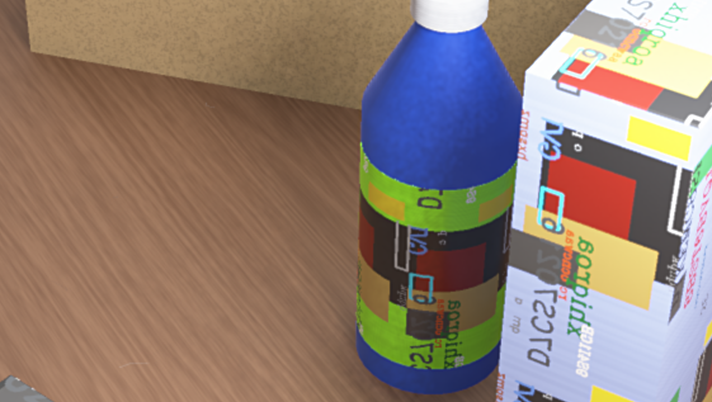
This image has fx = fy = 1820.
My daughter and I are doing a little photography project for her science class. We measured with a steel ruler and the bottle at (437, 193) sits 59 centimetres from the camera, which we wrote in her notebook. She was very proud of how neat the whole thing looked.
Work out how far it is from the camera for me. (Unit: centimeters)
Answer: No need to estimate: it's 59 centimetres.
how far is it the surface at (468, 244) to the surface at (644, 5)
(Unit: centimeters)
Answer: 13 centimetres
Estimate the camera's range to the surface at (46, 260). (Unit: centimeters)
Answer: 70 centimetres from the camera.
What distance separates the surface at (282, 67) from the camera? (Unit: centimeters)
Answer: 78 centimetres.
